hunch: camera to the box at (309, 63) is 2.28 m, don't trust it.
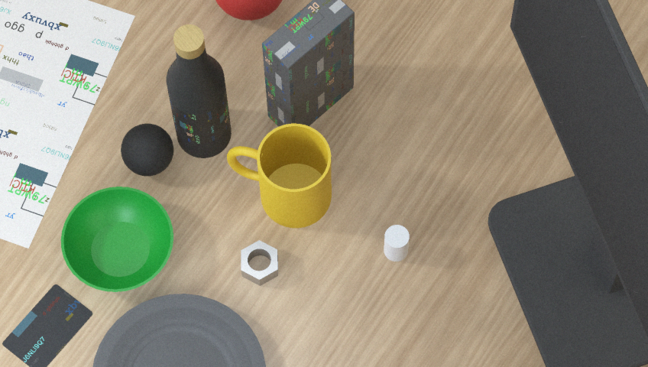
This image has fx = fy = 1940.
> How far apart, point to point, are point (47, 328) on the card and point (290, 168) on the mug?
About 0.31 m, straight-line.
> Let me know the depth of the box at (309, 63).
About 1.98 m from the camera.
